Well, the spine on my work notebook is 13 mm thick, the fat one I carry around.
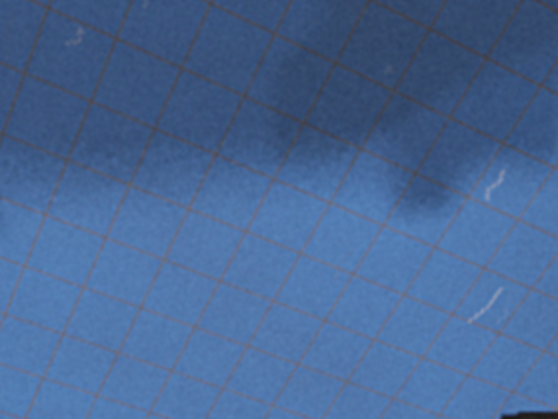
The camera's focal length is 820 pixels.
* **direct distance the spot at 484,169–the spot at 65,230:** 71 mm
